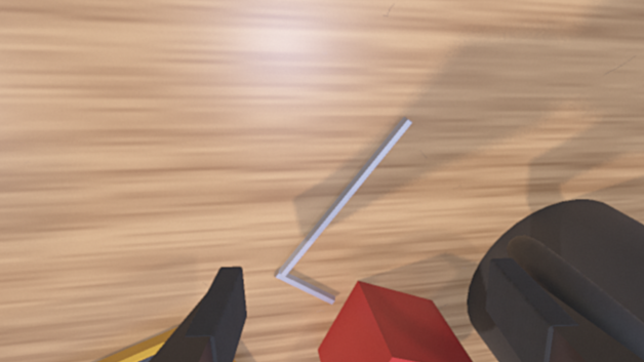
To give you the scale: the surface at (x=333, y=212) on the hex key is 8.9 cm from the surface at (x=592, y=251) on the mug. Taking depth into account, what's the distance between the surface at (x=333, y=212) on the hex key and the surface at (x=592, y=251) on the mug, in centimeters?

8.9 cm.

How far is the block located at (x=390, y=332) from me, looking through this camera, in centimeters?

13.4 cm.

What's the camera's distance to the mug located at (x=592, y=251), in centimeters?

13.5 cm.

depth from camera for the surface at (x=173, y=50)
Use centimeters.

10.9 cm.

